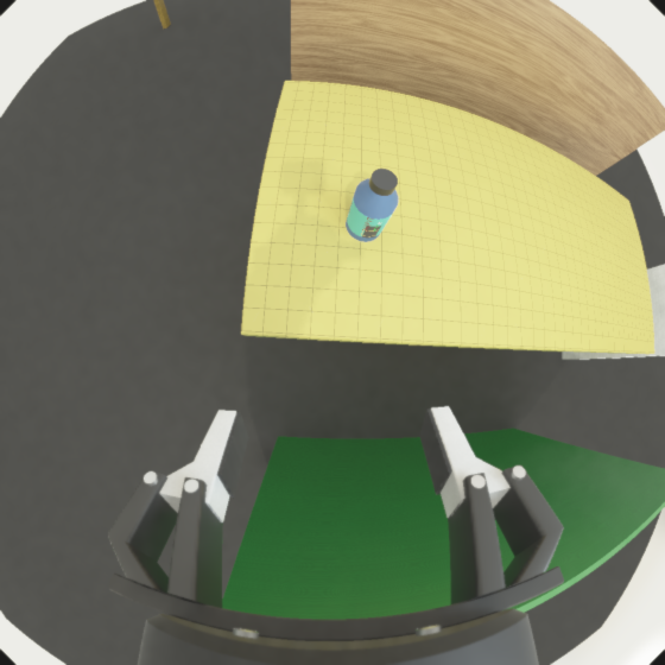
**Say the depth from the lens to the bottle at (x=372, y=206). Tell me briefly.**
Looks like 29.9 centimetres.

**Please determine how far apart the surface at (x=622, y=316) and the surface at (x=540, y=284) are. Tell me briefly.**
Looks like 34.6 centimetres.

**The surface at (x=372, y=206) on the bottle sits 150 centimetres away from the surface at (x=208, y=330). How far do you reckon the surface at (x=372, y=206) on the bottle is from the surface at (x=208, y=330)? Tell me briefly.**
Straight line: 150 centimetres.

